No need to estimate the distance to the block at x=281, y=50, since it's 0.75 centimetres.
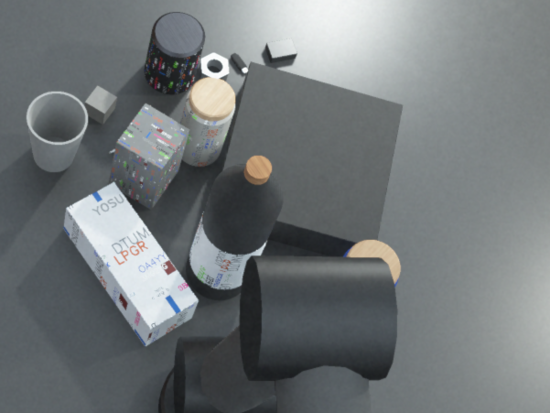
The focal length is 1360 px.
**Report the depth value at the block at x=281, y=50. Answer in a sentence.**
0.75 centimetres can't be right. It looks like about 200.3 centimetres.

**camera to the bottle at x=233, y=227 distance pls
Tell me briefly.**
Roughly 162.7 centimetres from the viewpoint.

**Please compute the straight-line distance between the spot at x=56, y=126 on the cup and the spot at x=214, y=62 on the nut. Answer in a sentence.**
That's roughly 26.1 centimetres.

